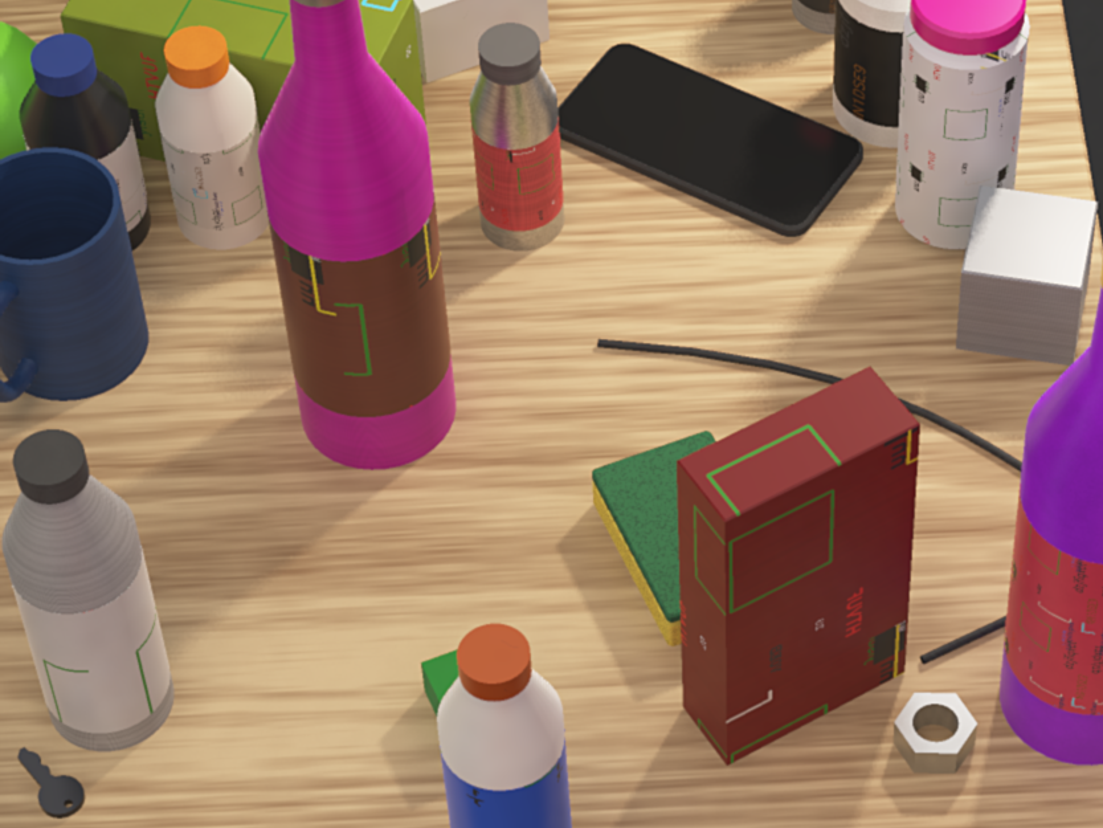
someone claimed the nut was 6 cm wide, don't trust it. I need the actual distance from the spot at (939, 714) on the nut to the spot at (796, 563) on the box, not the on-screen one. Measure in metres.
0.14 meters
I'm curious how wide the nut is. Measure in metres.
0.04 meters
